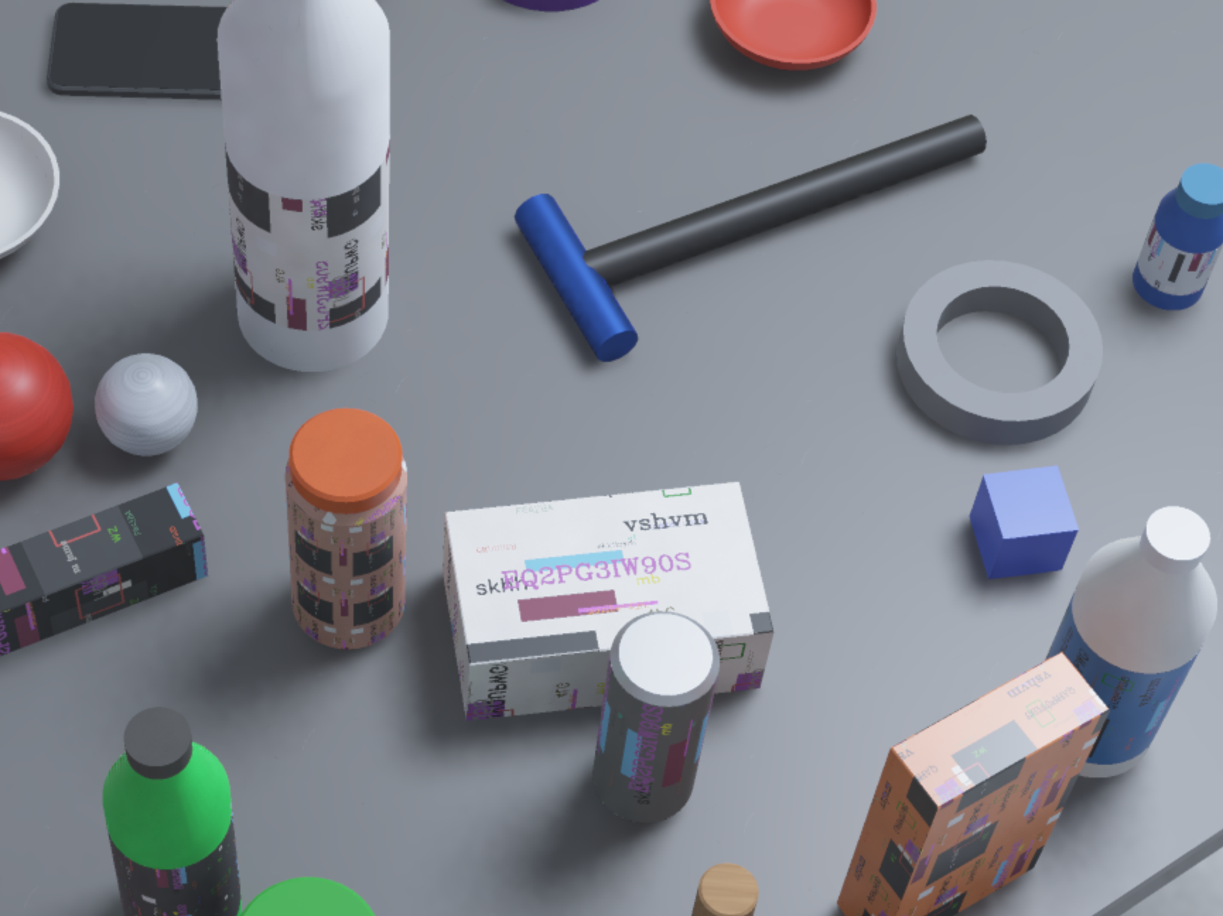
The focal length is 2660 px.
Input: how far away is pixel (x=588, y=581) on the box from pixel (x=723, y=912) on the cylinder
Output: 0.19 m
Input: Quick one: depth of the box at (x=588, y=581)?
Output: 1.39 m
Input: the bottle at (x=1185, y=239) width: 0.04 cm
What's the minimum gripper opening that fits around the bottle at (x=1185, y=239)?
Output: 0.04 cm can't be right. It looks like about 0.04 m.
